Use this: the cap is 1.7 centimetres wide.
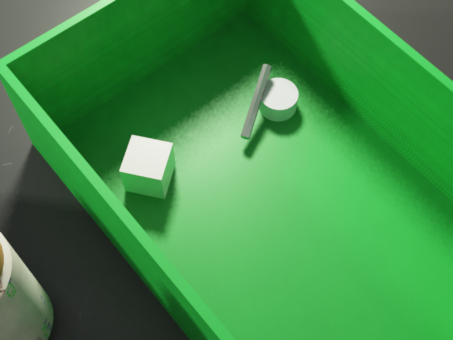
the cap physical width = 1.7 centimetres
